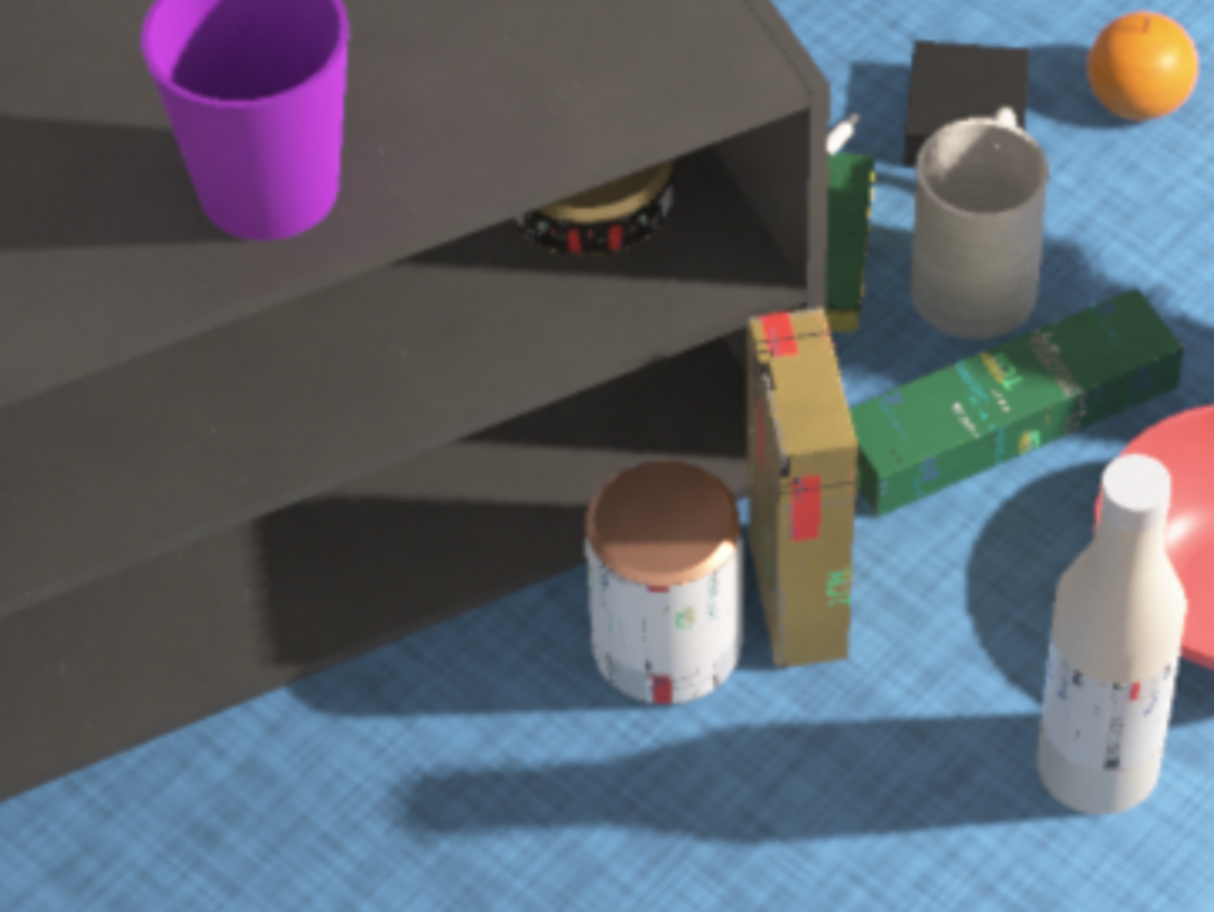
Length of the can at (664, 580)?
0.12 metres.
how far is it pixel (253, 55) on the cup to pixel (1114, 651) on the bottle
0.47 metres.
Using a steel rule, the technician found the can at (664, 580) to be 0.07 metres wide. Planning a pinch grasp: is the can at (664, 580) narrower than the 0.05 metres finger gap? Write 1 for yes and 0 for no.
0
